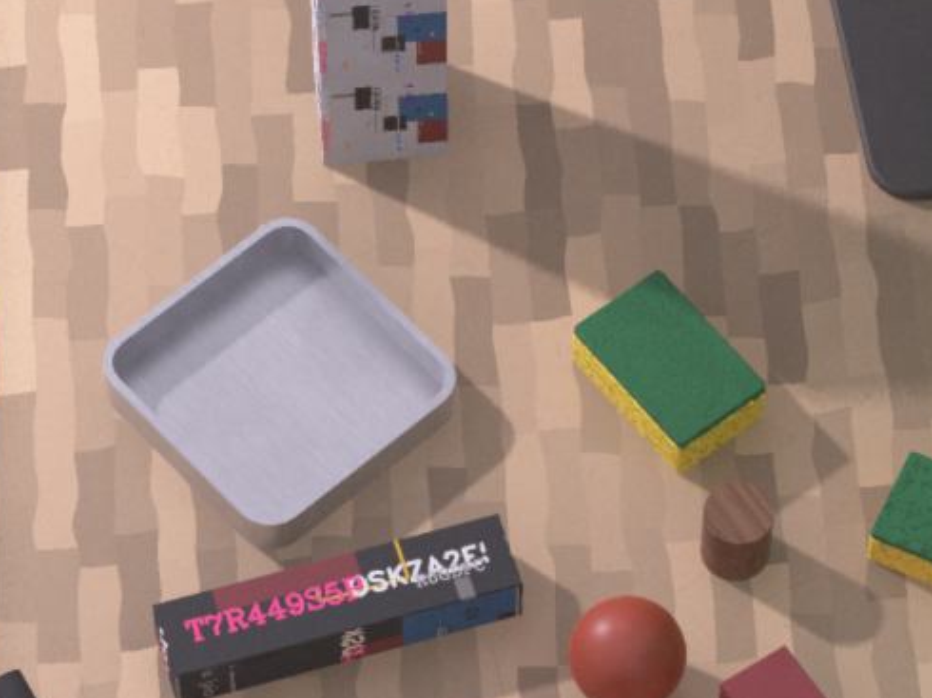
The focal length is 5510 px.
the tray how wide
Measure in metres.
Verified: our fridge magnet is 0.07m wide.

approximately 0.15m

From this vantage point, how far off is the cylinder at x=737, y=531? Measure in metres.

approximately 2.88m

